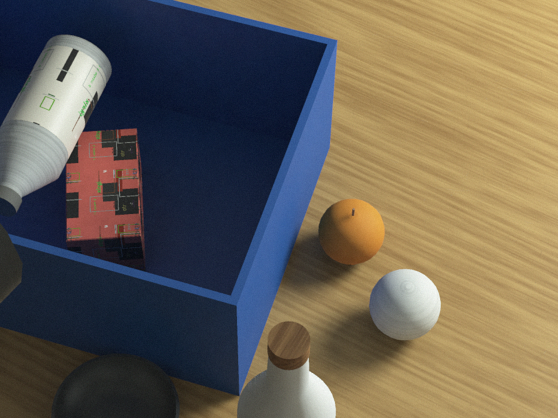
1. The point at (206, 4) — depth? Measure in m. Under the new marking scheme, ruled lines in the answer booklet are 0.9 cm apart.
1.52
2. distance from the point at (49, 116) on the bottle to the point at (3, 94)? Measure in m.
0.2
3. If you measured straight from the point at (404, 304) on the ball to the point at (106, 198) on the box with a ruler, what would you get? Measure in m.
0.3
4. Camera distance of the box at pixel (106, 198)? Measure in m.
1.29
